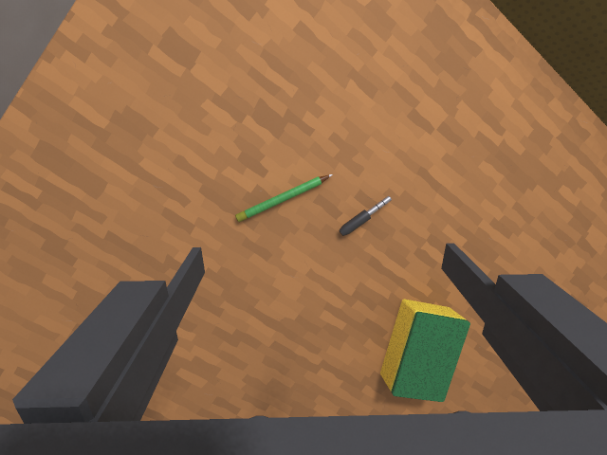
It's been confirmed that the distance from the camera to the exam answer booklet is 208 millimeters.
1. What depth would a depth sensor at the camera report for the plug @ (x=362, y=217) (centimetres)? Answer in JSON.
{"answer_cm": 33.4}
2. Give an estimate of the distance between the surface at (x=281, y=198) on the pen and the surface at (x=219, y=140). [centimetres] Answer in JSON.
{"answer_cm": 8.2}
